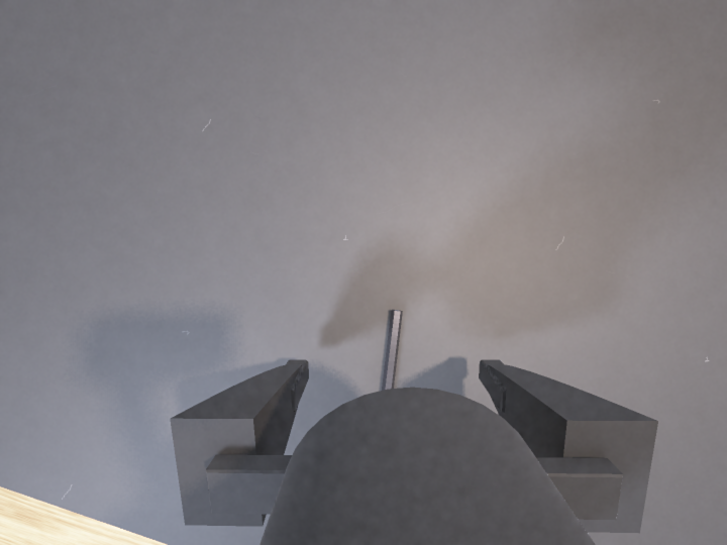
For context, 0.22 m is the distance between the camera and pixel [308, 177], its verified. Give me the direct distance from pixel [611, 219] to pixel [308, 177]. 0.222 m
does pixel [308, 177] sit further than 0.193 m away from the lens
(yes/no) Yes
